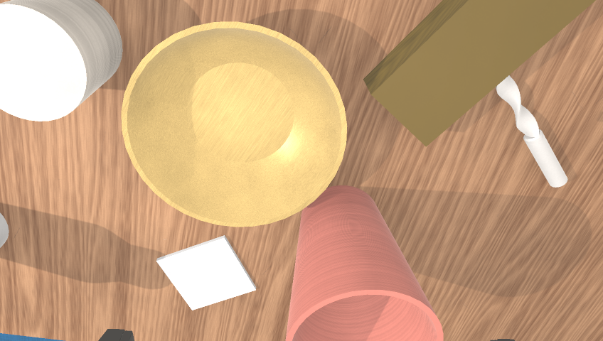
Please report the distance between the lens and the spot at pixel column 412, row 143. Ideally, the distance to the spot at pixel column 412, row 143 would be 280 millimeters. 283 millimeters
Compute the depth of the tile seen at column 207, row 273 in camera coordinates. 327 millimeters
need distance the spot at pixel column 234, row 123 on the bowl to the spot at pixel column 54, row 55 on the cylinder 102 millimeters
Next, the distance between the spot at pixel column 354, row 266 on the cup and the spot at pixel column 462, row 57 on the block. 121 millimeters
